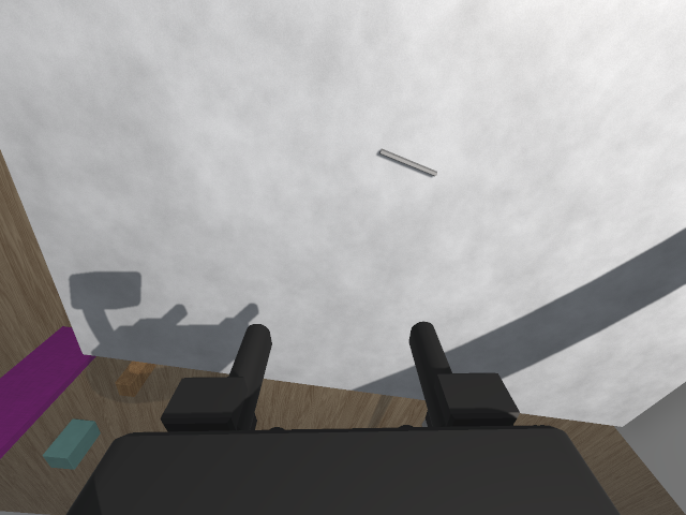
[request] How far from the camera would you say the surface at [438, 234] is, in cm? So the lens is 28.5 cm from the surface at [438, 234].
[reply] 28.5
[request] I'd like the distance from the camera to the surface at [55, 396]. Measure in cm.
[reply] 124.3
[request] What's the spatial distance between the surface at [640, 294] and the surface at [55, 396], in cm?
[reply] 198.9
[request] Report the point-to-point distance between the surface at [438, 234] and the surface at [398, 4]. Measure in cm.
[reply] 19
